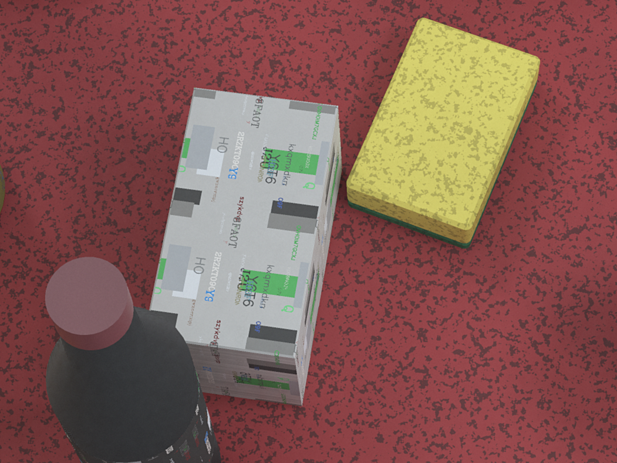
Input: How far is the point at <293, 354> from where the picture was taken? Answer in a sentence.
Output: The z-distance from the camera to the point at <293, 354> is 874 mm.
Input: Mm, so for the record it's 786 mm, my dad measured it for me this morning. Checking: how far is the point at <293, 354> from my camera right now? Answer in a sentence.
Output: The z-distance from the camera to the point at <293, 354> is 786 mm.
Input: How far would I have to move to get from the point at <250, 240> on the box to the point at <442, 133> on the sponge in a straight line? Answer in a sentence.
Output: Measured in 3D, the distance from the point at <250, 240> on the box to the point at <442, 133> on the sponge is 111 mm.
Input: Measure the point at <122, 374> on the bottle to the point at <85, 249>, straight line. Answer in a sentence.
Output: Measured point to point, the point at <122, 374> on the bottle and the point at <85, 249> are 202 mm apart.
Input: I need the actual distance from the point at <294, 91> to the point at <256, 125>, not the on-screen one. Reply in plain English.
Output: Straight-line distance, the point at <294, 91> to the point at <256, 125>: 82 mm.
